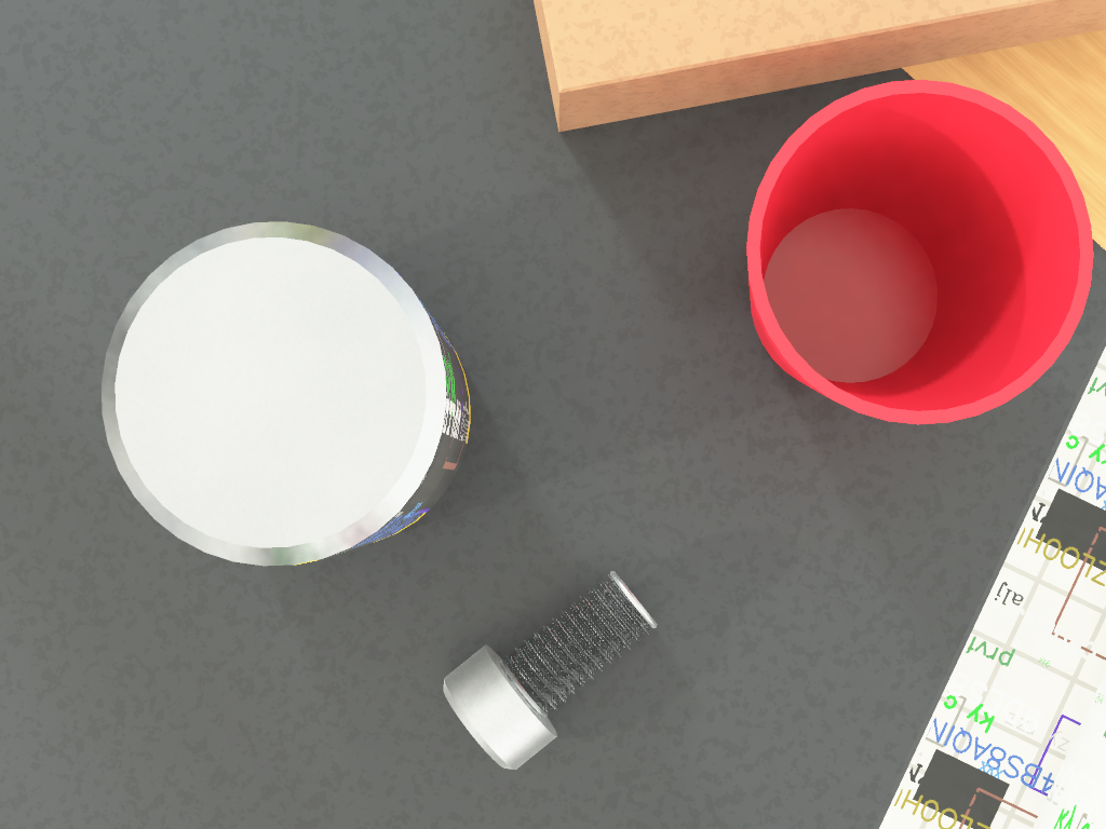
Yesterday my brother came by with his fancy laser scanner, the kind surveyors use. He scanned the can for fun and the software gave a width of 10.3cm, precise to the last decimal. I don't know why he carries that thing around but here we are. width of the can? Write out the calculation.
True size = 10.3 cm (as stated)
So the width is 10.3 cm.
